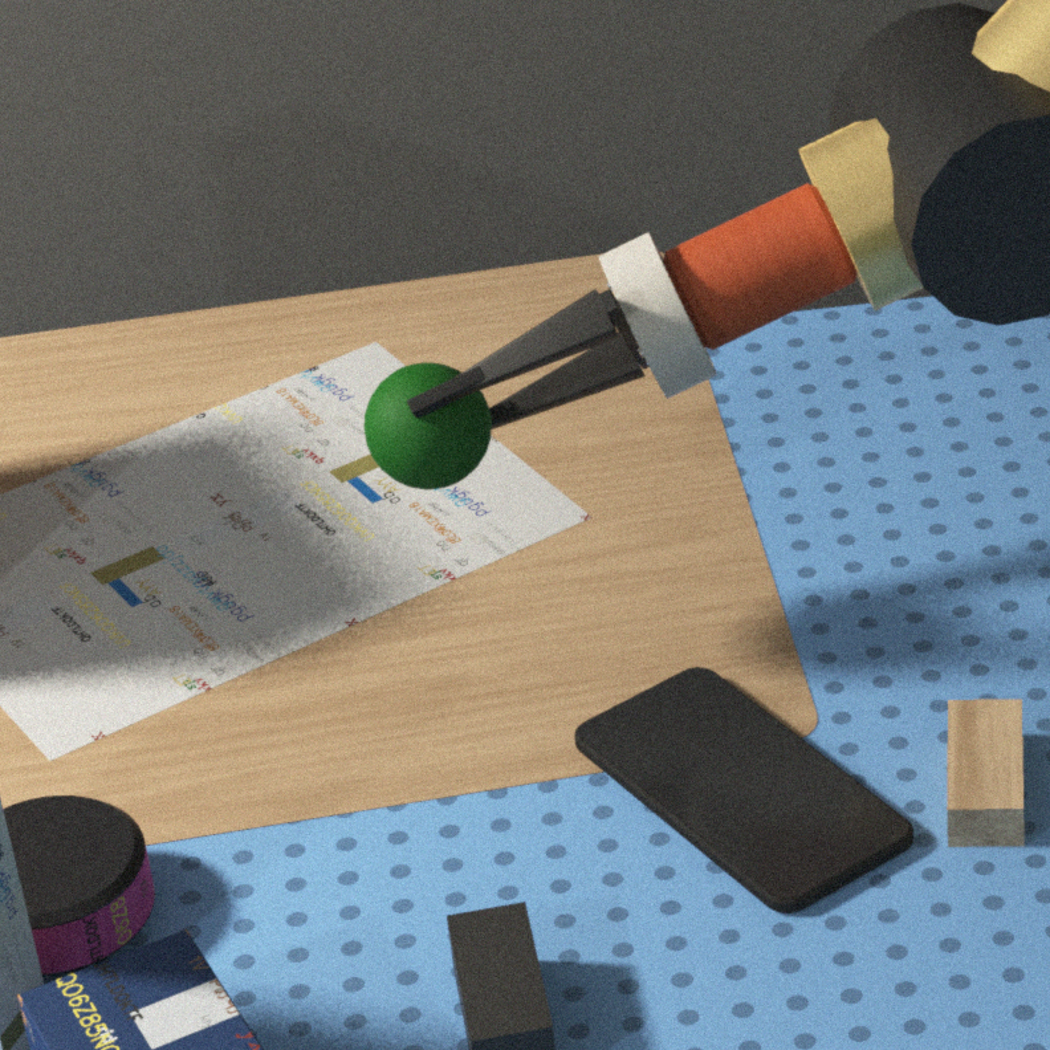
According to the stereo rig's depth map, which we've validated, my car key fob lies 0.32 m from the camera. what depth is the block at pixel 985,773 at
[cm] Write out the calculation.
Actual span ≈ 3.2 cm
Endpoints: (948, 772), (1022, 772)
Span in the image = 1022 − 948 = 74 px
Focal length ≈ 3470 px
Depth = focal length × actual span ÷ span in the image = 3470 × 3.2 ÷ 74 = 150.1 cm
